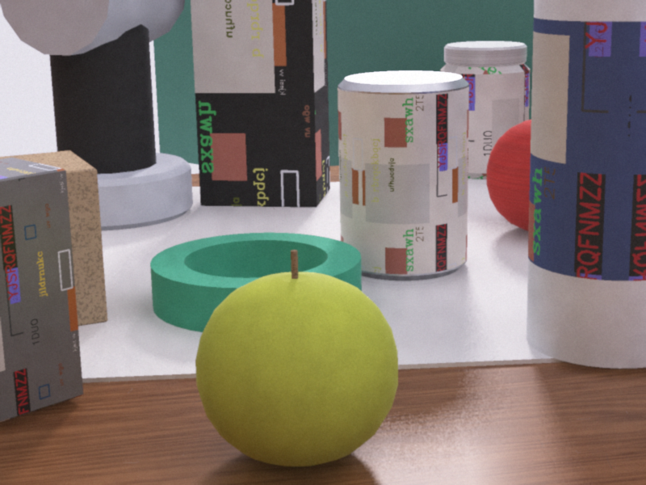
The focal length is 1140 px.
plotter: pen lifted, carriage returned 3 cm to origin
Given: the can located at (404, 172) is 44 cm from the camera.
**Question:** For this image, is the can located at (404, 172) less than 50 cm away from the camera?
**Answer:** Yes

